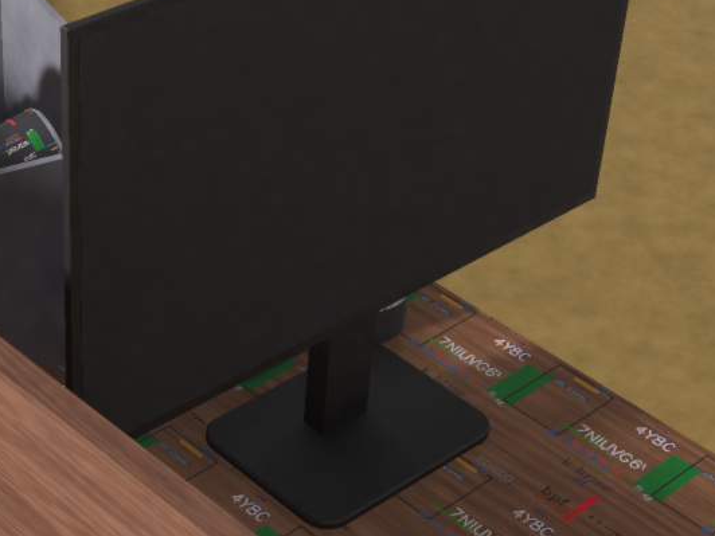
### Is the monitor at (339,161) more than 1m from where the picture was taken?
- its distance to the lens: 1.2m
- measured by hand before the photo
yes

